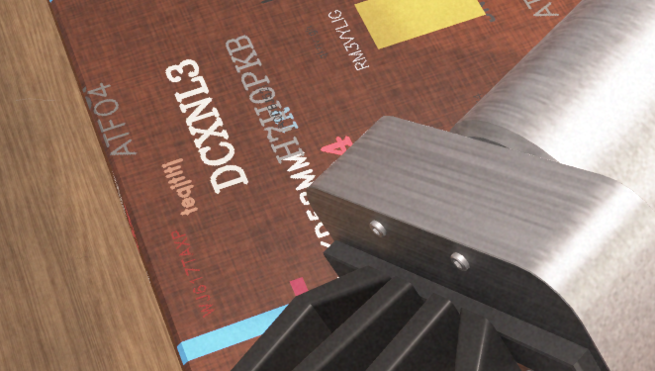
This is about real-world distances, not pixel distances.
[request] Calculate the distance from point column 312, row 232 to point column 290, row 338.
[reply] 17.3 cm
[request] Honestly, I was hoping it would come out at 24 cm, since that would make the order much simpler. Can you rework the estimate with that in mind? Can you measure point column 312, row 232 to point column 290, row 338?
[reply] 17.3 cm
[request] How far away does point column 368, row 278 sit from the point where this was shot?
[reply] 35.6 cm
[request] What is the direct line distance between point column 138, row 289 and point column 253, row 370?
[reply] 105.6 cm
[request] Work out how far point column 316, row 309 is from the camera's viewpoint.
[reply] 36.2 cm
